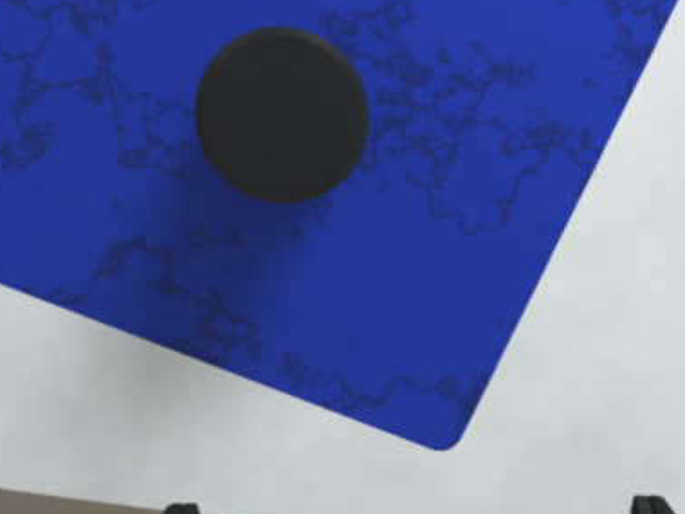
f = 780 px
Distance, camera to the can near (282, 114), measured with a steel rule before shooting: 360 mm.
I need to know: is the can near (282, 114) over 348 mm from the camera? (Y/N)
Y
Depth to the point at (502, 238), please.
500 mm
